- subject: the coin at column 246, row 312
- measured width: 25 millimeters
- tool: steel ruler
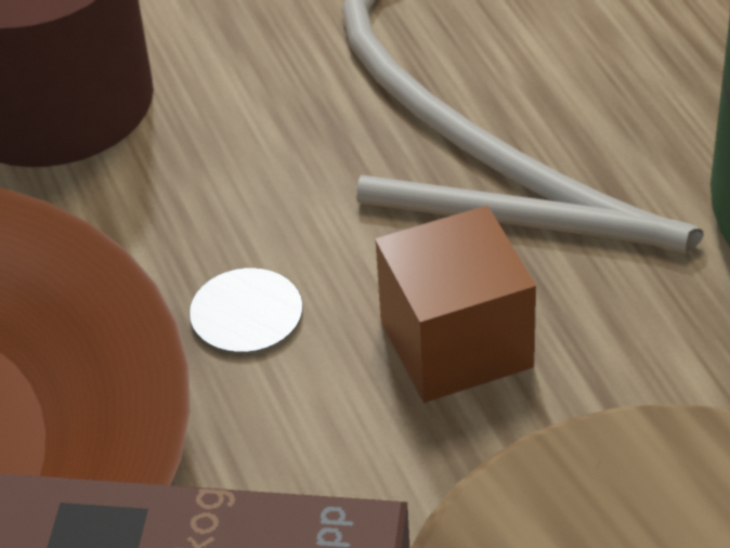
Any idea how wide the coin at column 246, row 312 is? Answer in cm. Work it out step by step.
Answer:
Actual span ≈ 2.5 cm (as stated)
There's nothing to calculate: the width is 2.5 cm.
